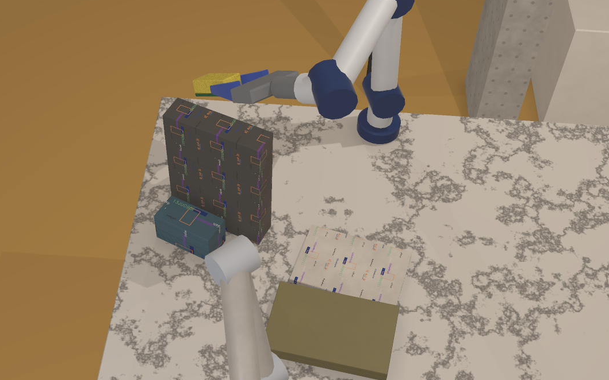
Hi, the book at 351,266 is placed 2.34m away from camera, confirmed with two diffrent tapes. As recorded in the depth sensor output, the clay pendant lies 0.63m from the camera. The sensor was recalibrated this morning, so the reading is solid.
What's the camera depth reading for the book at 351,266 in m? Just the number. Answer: 2.34
